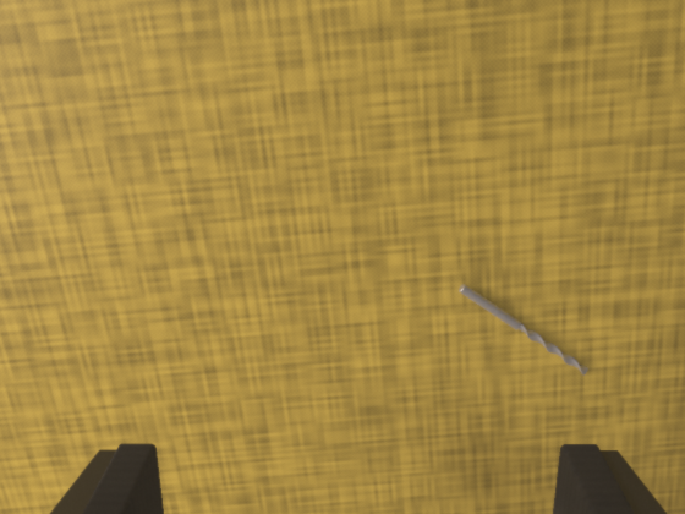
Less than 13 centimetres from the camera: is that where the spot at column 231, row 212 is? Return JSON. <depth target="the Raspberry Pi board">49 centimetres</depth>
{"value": false}
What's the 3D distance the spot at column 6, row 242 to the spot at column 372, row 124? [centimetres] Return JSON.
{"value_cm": 11.7}
